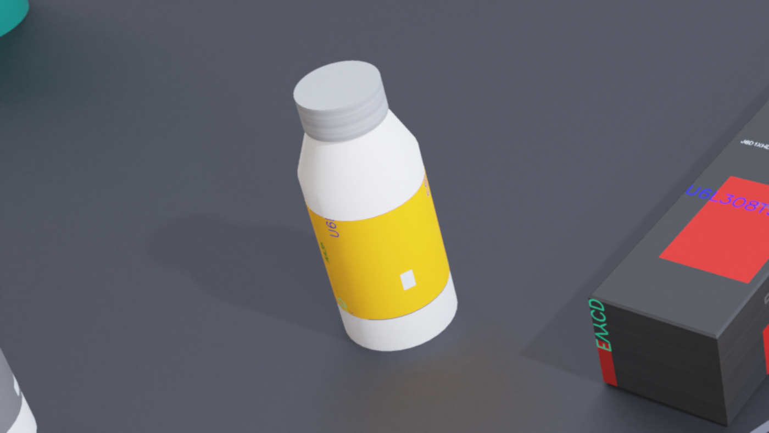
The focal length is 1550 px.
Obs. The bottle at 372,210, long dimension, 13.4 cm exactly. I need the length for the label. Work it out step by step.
Actual span = 13.4 cm (your figure)
There's nothing to calculate: the length is 13.4 cm.
